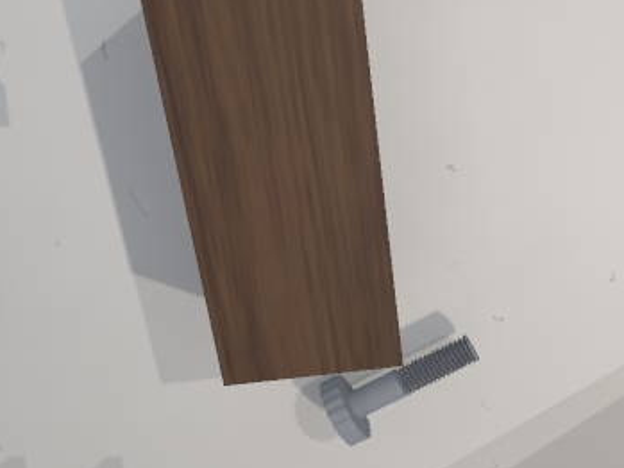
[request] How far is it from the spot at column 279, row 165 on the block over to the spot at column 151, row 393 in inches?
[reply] Approximately 4.9 in.
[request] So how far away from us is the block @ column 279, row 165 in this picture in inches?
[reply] Approximately 7.6 in.
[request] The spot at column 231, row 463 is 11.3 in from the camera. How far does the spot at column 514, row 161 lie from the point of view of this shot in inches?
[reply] It's 9.6 in away.
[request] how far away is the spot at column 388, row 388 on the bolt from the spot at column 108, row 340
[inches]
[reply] 4 in
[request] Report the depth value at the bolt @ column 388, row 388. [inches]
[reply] It's 10.1 in away.
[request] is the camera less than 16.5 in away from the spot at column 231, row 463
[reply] Yes.
